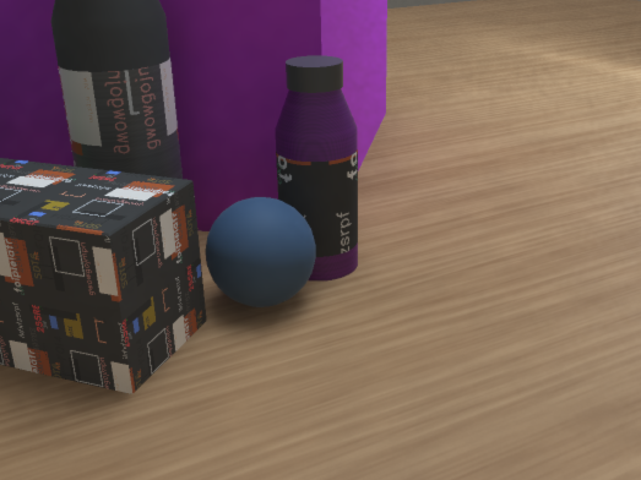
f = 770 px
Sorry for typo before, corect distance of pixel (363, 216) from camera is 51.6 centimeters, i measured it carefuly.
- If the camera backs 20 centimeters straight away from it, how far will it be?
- 71.6 centimeters
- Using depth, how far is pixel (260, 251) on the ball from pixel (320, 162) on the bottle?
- 6.2 centimeters
